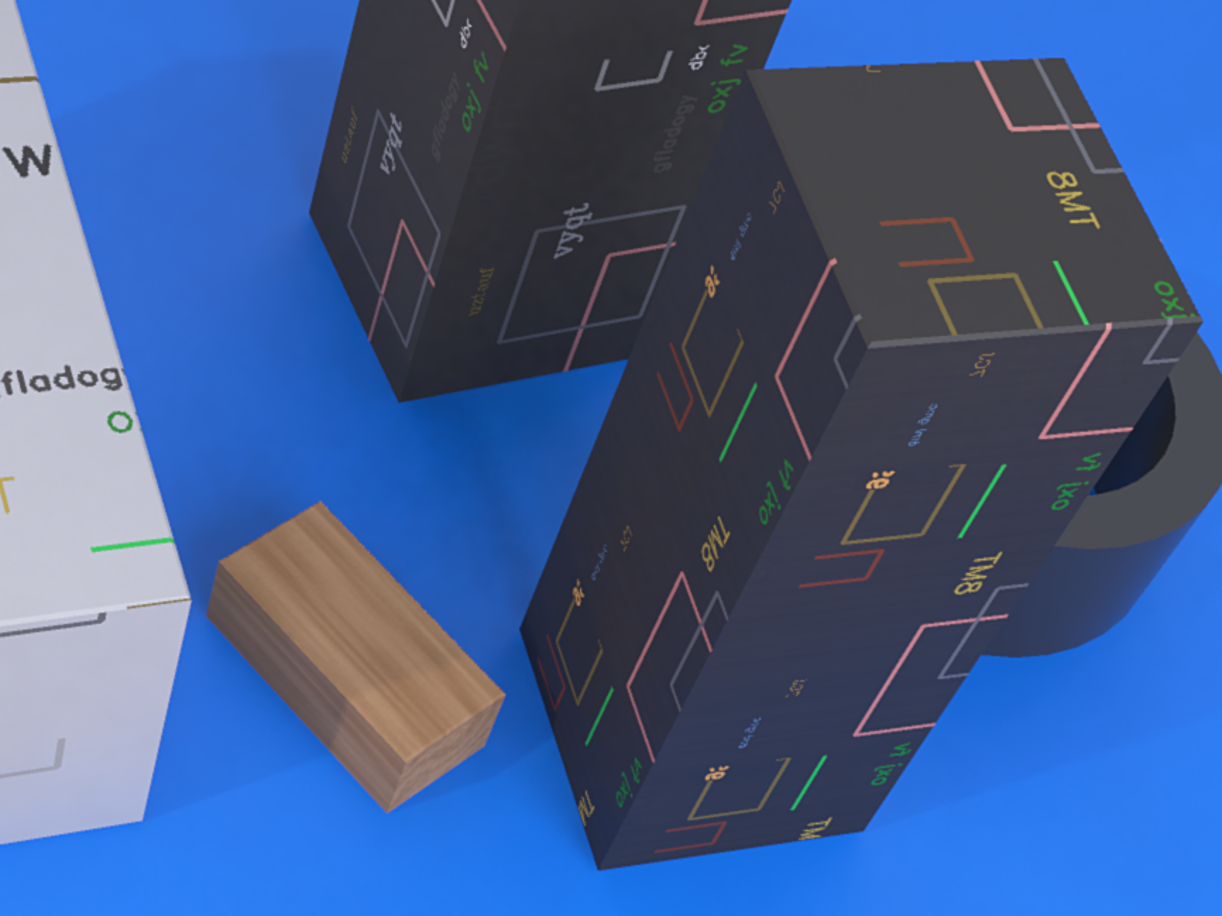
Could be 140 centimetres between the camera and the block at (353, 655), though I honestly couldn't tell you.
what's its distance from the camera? Roughly 59 centimetres from the viewpoint.
